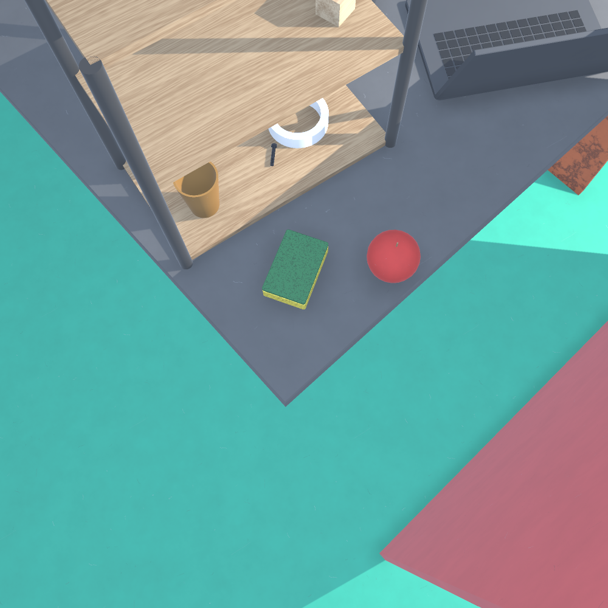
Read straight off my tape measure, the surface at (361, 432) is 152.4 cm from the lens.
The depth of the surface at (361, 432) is 152.4 cm.
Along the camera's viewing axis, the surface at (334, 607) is 139.5 cm out.
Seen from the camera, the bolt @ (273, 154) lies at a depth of 100.5 cm.
